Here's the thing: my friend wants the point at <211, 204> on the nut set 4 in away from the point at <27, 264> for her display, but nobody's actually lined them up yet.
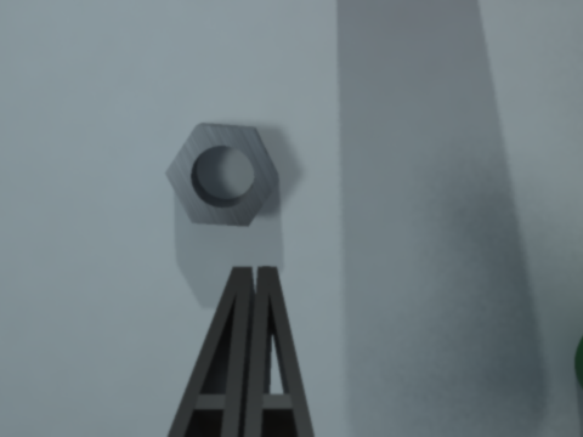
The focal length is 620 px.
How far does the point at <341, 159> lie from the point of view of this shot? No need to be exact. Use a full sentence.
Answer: The camera is separated from the point at <341, 159> by 10 in.
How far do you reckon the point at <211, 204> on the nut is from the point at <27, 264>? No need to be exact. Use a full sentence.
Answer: The straight-line distance between the point at <211, 204> on the nut and the point at <27, 264> is 3 in.
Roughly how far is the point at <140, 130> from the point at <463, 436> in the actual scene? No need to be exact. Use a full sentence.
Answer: The straight-line distance between the point at <140, 130> and the point at <463, 436> is 8 in.
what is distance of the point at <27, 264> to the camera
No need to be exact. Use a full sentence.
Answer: The depth of the point at <27, 264> is 11 in.
